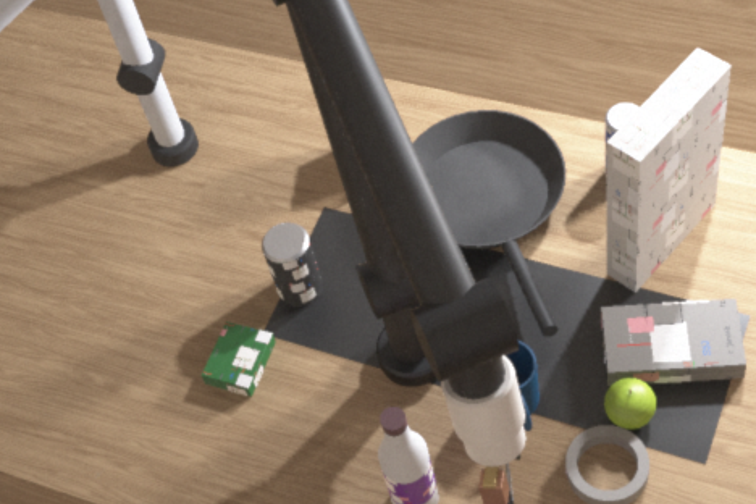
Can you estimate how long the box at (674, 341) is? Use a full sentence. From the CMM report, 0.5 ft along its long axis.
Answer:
The overall length of the box at (674, 341) works out to 0.5 ft.
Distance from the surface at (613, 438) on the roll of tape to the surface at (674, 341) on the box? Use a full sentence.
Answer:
From the surface at (674, 341) on the box to the surface at (613, 438) on the roll of tape it is 0.4 ft.
